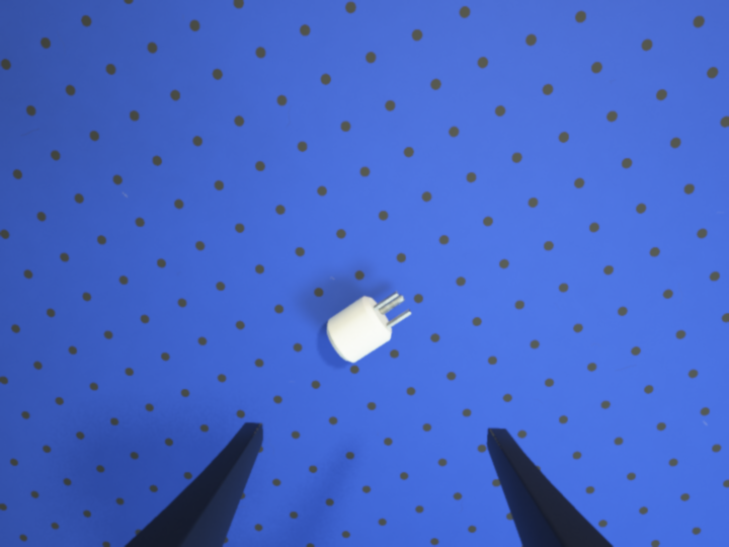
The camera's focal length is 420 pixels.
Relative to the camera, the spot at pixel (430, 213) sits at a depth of 24.8 cm.
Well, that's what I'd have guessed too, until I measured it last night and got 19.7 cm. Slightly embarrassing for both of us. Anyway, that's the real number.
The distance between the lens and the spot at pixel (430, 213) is 19.7 cm.
